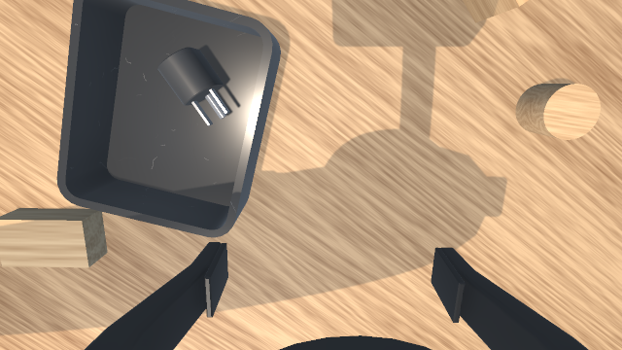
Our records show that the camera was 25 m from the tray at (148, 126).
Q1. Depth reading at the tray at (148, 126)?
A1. That 25 m doesn't fit this picture. I'd estimate 25 cm.

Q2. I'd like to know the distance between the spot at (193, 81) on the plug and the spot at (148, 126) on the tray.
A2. about 6 cm

